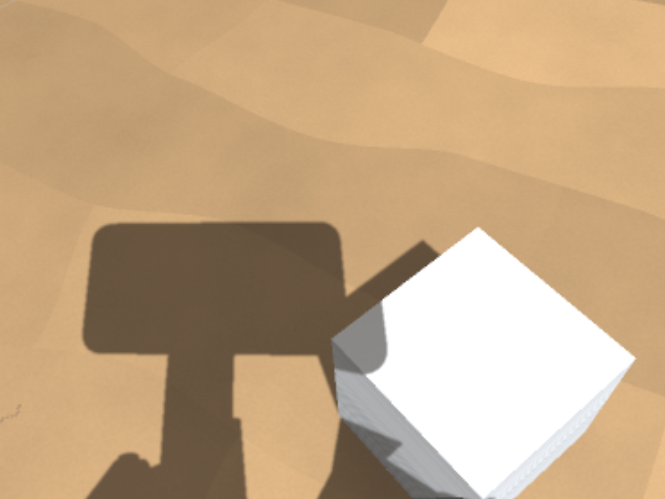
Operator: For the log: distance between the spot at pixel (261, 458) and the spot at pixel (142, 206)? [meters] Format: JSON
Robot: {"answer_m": 0.079}
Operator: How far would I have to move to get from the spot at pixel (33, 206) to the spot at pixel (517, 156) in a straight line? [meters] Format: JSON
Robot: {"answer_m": 0.133}
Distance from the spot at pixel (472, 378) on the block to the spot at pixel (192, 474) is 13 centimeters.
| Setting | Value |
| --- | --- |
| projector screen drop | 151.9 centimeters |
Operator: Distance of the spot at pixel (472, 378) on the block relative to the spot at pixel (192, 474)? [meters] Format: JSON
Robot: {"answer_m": 0.13}
